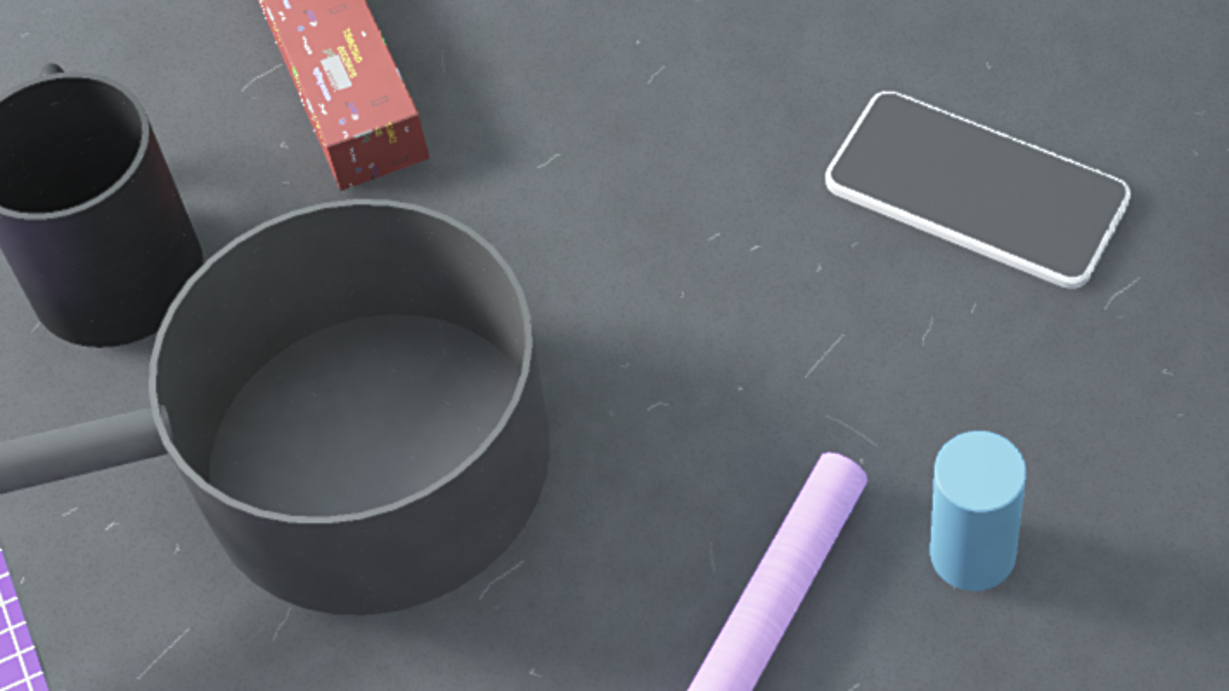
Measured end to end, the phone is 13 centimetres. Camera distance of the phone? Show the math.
True size ≈ 13.0 cm (your figure)
Edges: (850, 137), (1108, 239)
Size in the image = √((1108 − 850)² + (239 − 137)²) = 277 px
Focal length ≈ 2260 px
Distance = focal length × true size / size in the image = 2260 × 13.0 / 277 = 106.1 cm
